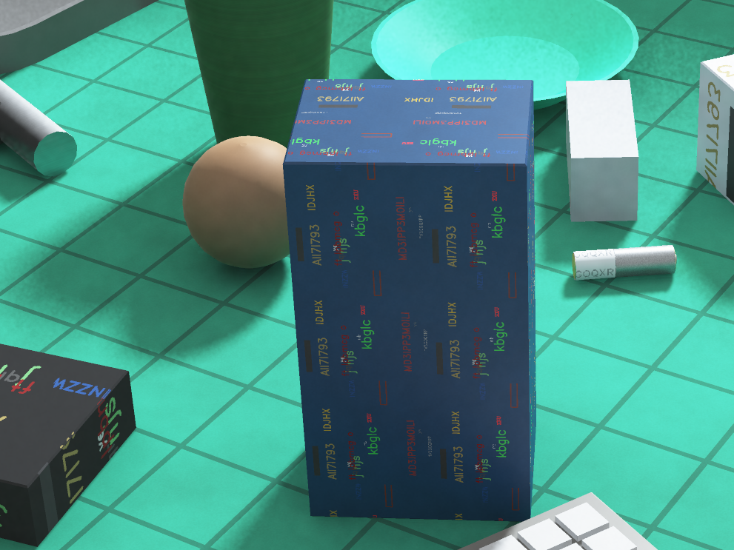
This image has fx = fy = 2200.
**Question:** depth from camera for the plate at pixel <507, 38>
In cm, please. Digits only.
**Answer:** 132

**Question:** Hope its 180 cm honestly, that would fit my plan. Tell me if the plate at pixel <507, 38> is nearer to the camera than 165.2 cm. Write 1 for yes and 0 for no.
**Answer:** 1

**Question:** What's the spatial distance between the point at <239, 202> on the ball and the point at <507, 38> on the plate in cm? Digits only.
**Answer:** 30.1

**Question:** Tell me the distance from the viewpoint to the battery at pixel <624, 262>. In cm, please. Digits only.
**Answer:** 109

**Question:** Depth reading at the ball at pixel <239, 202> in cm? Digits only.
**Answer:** 108

